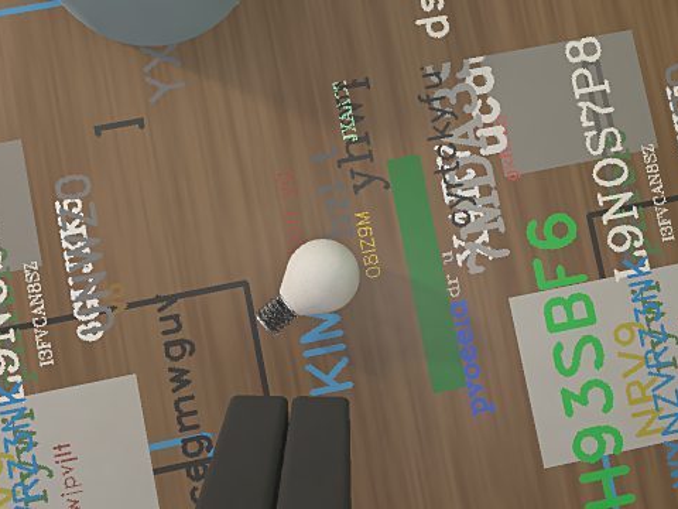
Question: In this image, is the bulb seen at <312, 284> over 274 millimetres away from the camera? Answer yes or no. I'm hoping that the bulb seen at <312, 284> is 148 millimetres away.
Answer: No

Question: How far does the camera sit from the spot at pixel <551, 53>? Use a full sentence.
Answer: The range from the camera to the spot at pixel <551, 53> is 212 millimetres.

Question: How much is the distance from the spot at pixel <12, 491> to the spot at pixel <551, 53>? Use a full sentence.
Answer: The segment joining the spot at pixel <12, 491> and the spot at pixel <551, 53> has a length of 323 millimetres.

